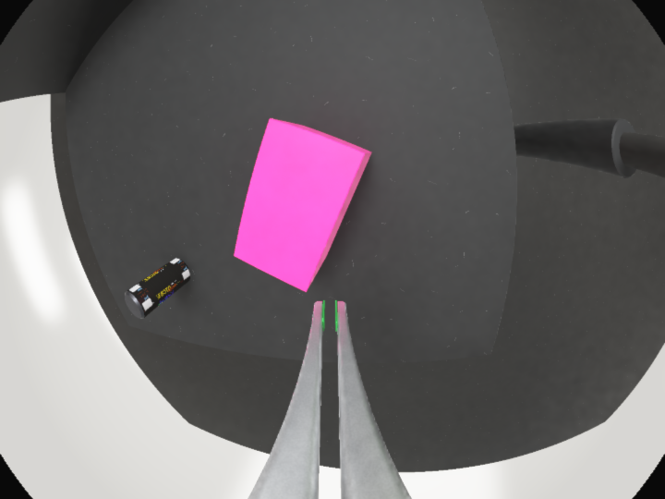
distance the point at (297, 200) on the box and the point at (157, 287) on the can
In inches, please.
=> 12
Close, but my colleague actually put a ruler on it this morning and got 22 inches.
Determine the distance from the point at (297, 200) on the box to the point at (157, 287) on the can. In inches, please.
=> 22
